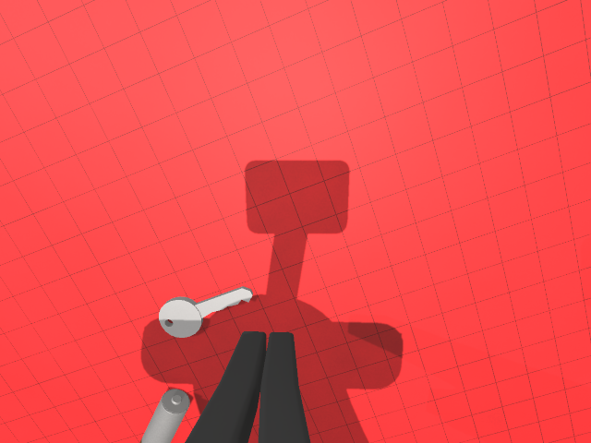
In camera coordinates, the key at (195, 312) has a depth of 6 inches.
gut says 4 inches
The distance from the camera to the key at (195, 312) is 6 inches.
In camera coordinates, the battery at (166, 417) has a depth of 6 inches.
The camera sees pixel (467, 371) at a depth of 6 inches.
